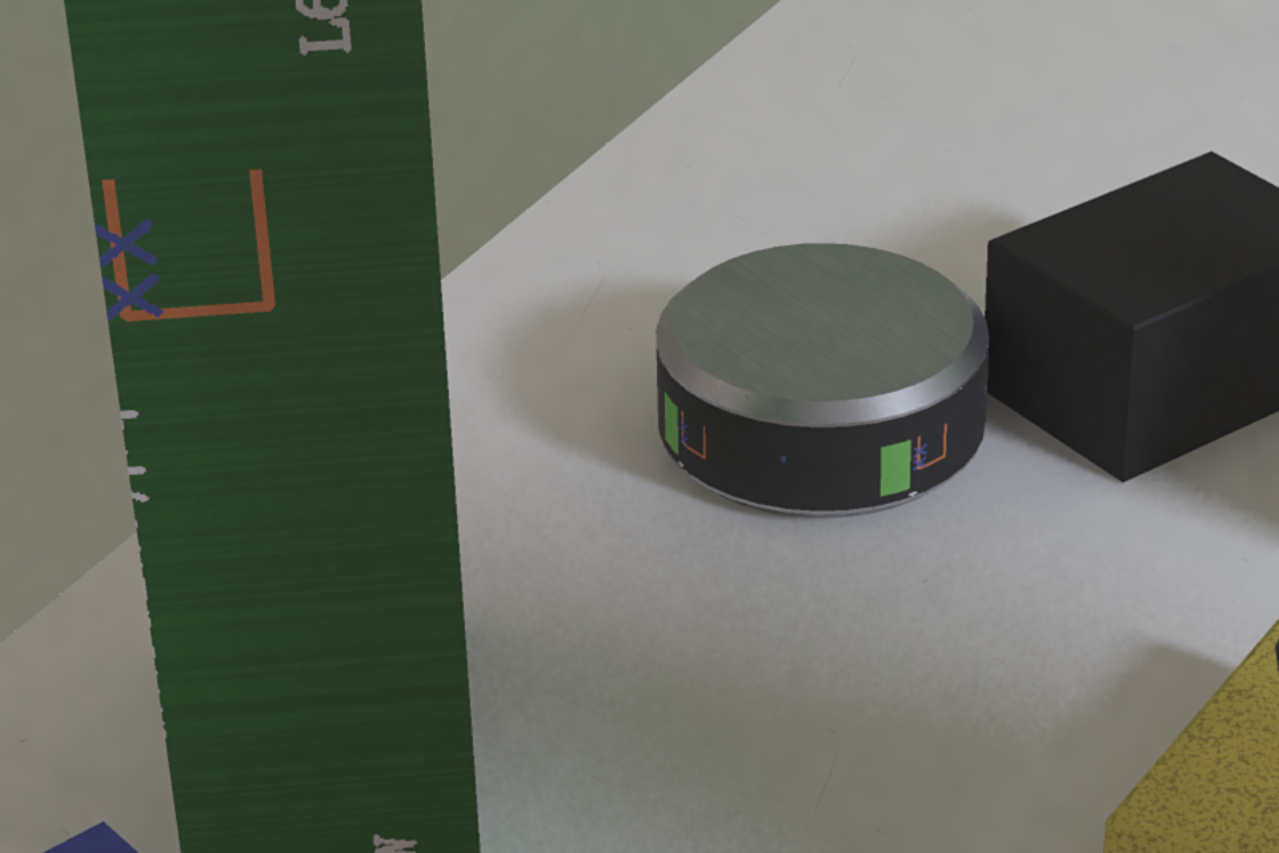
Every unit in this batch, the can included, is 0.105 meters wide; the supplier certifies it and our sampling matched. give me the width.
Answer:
0.105 meters.
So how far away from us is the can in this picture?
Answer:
1 meter.
